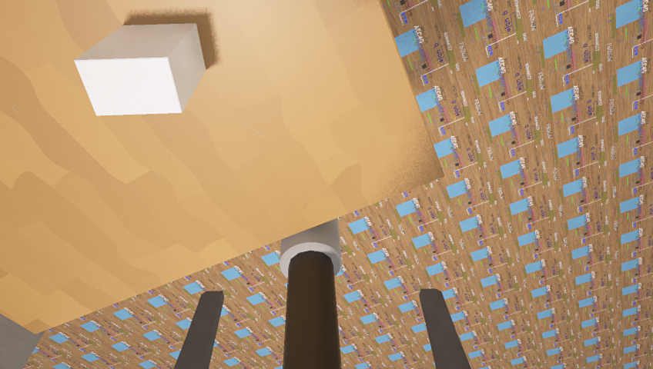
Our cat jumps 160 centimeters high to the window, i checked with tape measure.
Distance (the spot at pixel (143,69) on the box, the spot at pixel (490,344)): 250 centimeters
